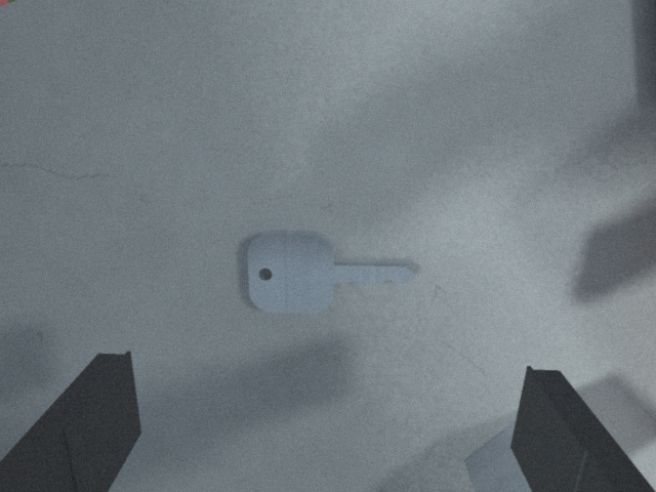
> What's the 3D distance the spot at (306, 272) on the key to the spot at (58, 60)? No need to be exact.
Taking depth into account, the spot at (306, 272) on the key and the spot at (58, 60) are 3 inches apart.
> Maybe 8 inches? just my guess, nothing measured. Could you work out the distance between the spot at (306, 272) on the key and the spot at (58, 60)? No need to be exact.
A straight line from the spot at (306, 272) on the key to the spot at (58, 60) would be 3 inches long.
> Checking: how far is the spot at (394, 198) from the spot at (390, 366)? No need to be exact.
The segment joining the spot at (394, 198) and the spot at (390, 366) has a length of 2 inches.
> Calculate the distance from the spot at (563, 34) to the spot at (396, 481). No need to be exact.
Between the spot at (563, 34) and the spot at (396, 481), the distance is 6 inches.
